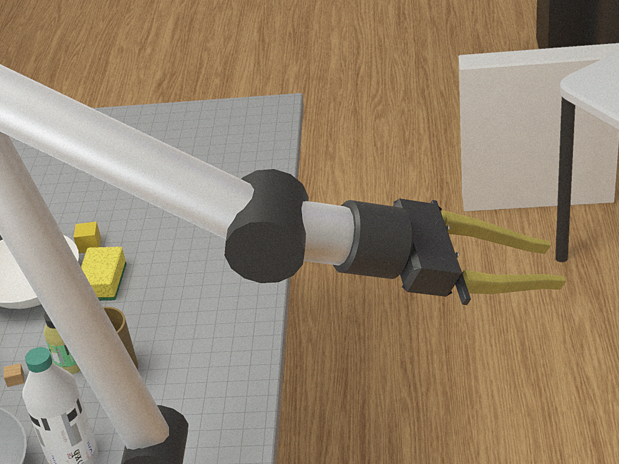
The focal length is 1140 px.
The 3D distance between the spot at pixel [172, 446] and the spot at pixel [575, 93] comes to 131 cm.
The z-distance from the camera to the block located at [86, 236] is 176 cm.
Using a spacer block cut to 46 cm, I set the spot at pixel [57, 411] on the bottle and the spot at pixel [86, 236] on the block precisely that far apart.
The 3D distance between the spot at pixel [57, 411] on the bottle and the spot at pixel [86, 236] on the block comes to 46 cm.
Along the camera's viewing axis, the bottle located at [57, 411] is 137 cm out.
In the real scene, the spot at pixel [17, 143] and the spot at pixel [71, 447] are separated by 82 cm, point to point.
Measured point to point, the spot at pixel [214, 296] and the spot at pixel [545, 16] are 176 cm apart.
